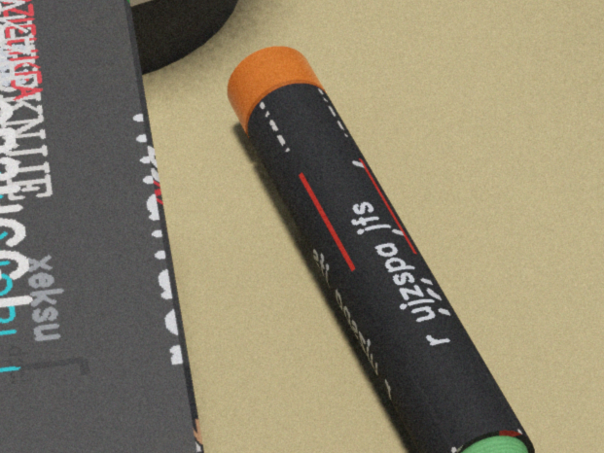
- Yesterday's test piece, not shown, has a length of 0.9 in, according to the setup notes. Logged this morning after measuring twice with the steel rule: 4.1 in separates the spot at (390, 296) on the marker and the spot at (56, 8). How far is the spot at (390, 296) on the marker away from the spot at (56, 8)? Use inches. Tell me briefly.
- I get 4.1 in.
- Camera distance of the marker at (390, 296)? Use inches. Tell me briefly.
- 20.8 in from the camera.
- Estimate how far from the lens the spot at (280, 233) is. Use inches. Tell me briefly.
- It's 22.5 in away.
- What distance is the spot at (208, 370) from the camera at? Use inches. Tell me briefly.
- 21.3 in from the camera.
